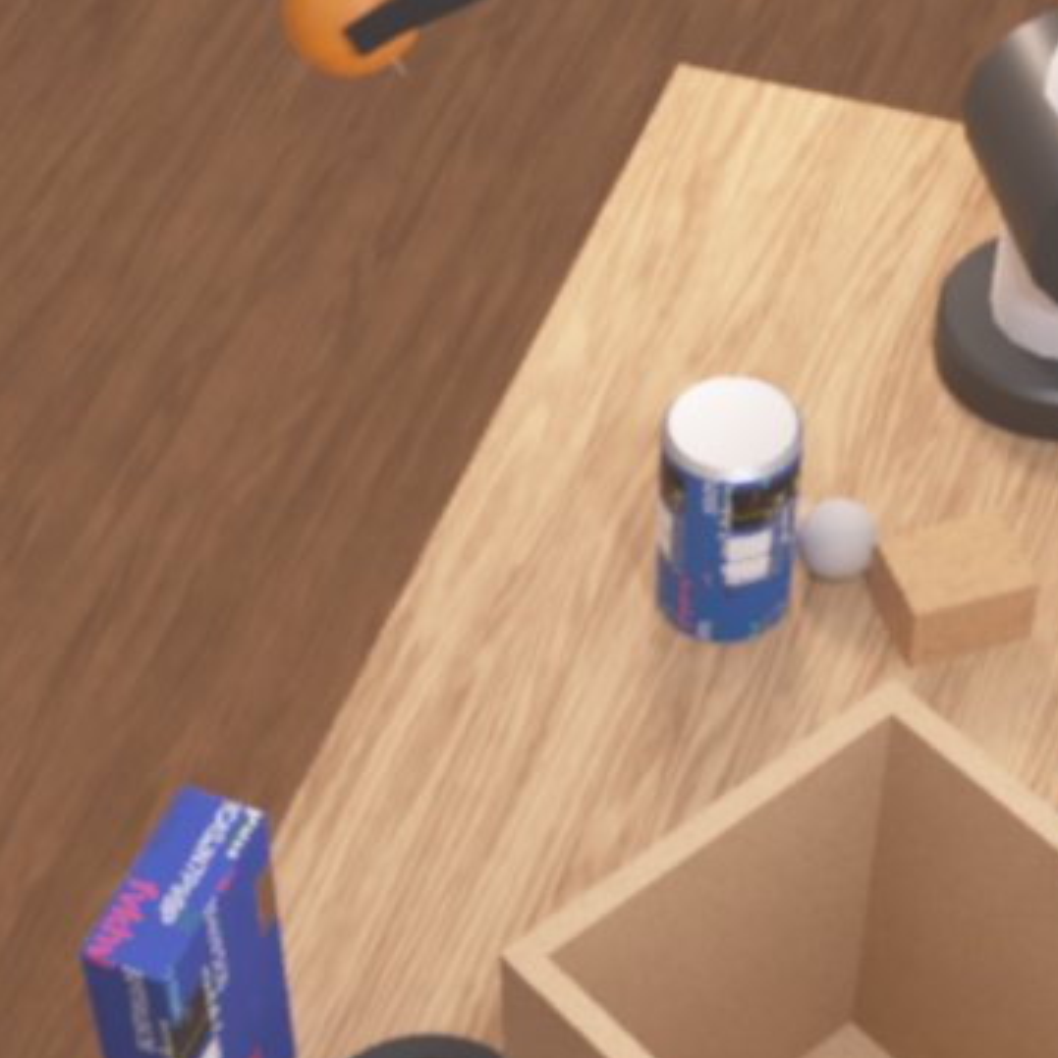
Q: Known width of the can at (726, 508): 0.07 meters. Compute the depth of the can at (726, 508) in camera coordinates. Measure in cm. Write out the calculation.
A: Physical size ≈ 7.0 cm (from the question)
Edges: (657, 506), (798, 513)
Size in the image = sqrt((798 - 657)^2 + (513 - 506)^2) = 141 px
Focal length ≈ 3120 px
Distance = focal length * physical size / size in the image = 3120 * 7.0 / 141 = 154.9 cm
